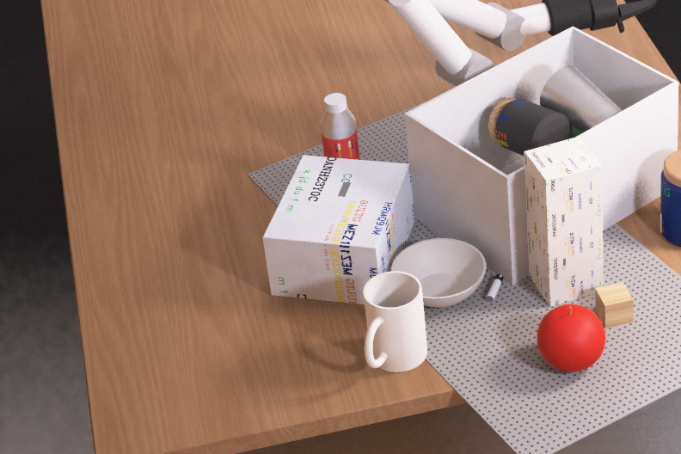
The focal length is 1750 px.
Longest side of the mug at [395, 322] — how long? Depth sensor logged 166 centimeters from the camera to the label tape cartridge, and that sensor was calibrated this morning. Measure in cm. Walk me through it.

Distance ≈ 212.2 cm
Edge pixels: (393, 271), (396, 371)
Apparent span = √((396 − 393)² + (371 − 271)²) = 100 px
Real span = distance × apparent span ÷ focal length = 212.2 × 100 ÷ 1750 = 12.1 cm
